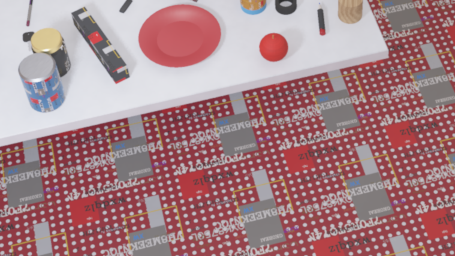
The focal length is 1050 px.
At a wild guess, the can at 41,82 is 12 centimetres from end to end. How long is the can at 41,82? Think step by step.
Depth: about 210.3 cm
Edge pixels: (32, 54), (51, 111)
Size in the image = sqrt((51 - 32)^2 + (111 - 54)^2) = 60 px
True size = depth * size in the image / focal length = 210.3 * 60 / 1050 = 12.0 cm
